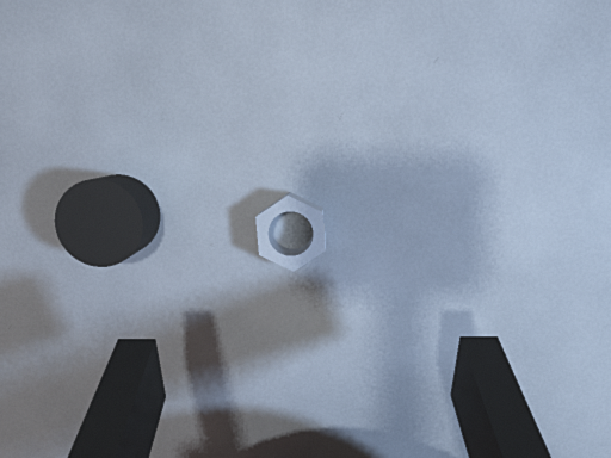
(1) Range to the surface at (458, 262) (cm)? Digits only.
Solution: 17.3
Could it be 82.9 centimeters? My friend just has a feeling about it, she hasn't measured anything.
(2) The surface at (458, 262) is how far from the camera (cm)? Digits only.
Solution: 17.3
